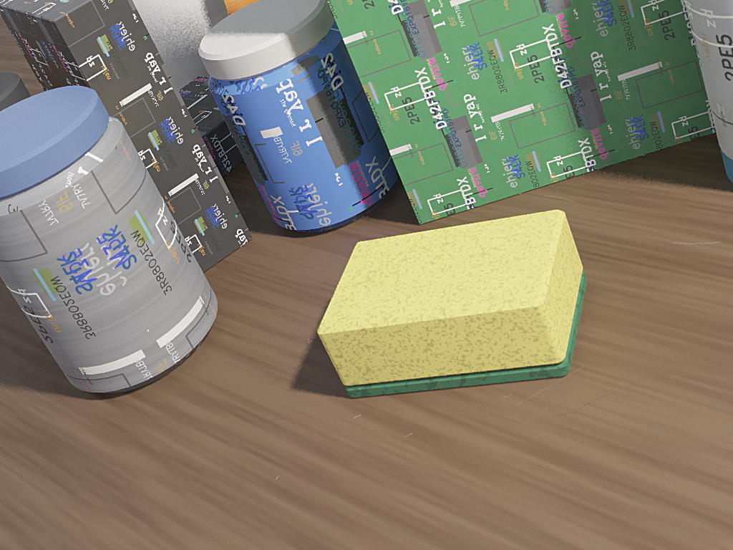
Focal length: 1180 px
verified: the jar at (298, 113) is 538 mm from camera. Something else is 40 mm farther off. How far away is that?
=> That would be 578 mm.
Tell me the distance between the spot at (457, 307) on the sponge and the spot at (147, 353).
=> It comes to 157 mm.
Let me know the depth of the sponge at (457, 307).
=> 422 mm.
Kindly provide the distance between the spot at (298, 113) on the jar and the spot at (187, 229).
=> 86 mm
